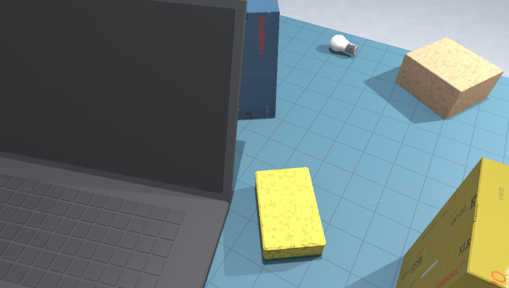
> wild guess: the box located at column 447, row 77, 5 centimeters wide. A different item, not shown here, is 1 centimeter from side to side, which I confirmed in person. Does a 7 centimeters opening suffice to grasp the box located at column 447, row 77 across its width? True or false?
False.
